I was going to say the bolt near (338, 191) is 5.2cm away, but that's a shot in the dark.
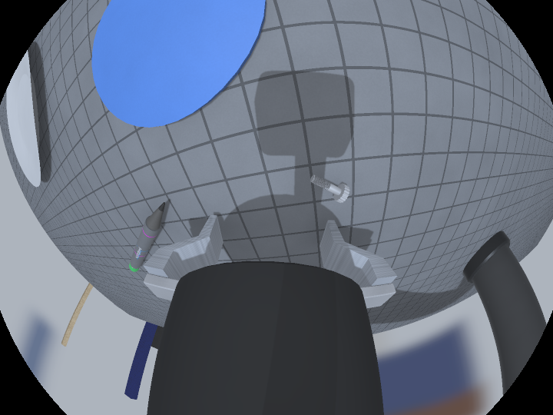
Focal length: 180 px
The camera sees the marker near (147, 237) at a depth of 10.9cm.
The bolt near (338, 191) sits 8.6cm from the camera.
